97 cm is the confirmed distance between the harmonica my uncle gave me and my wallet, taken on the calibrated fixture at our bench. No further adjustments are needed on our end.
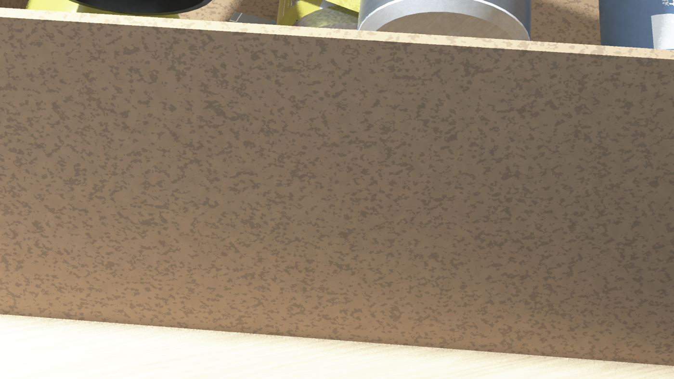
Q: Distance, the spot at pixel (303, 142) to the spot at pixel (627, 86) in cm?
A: 11.9 cm.
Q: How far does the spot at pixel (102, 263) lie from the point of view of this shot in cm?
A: 54.9 cm.
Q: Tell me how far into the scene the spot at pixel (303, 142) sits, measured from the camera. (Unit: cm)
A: 48.7 cm.
